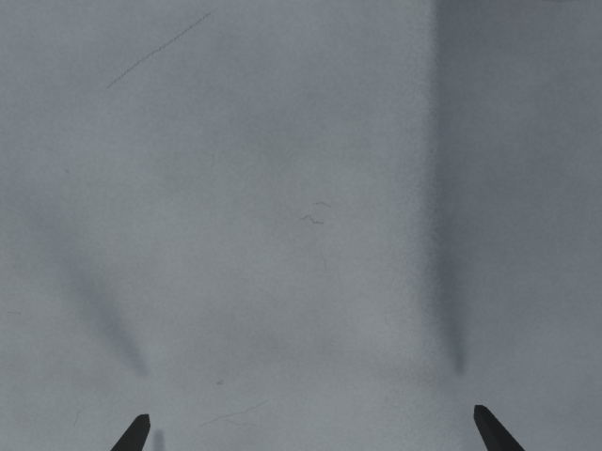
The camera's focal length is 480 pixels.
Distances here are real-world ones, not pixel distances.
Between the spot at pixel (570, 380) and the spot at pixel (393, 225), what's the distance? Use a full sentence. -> The 3D distance between the spot at pixel (570, 380) and the spot at pixel (393, 225) comes to 63 millimetres.
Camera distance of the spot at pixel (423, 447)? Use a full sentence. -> Along the camera's viewing axis, the spot at pixel (423, 447) is 131 millimetres out.
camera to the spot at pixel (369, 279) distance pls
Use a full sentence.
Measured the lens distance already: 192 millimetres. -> Measured from the camera, the spot at pixel (369, 279) is 192 millimetres away.
